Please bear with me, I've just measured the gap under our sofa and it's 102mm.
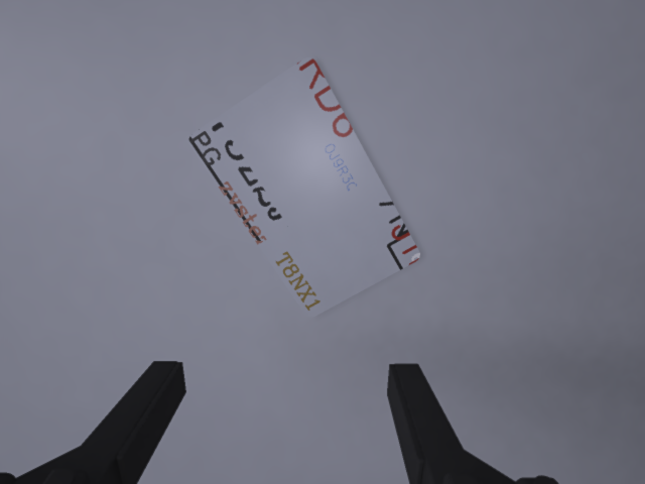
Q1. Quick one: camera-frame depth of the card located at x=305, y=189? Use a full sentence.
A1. In camera coordinates, the card located at x=305, y=189 has a depth of 127mm.

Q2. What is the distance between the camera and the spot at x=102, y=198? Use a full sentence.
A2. Seen from the camera, the spot at x=102, y=198 lies at a depth of 129mm.

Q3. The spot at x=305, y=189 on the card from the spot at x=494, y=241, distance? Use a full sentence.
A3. As the crow flies, the spot at x=305, y=189 on the card to the spot at x=494, y=241 is 78mm.

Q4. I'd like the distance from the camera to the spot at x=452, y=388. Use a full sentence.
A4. The range from the camera to the spot at x=452, y=388 is 154mm.

